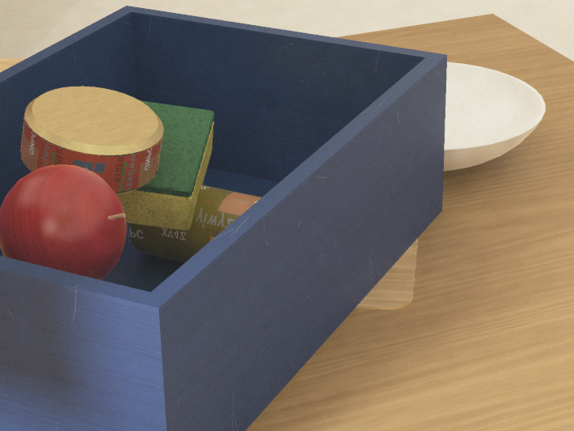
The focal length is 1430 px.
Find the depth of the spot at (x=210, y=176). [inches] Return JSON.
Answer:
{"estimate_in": 42.8}
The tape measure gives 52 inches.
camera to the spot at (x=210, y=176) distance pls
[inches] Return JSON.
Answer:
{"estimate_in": 52}
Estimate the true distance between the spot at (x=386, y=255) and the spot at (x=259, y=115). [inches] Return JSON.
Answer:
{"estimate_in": 8.3}
